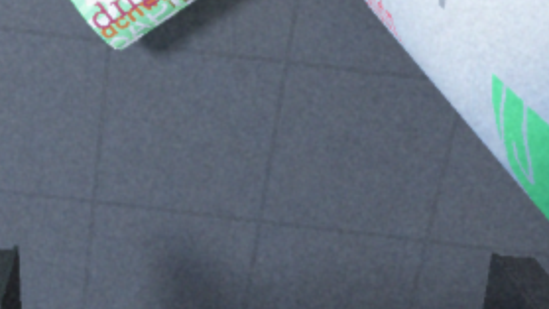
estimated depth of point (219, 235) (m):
0.23
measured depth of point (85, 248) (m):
0.23
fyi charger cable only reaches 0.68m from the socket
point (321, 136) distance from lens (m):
0.22
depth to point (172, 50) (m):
0.21
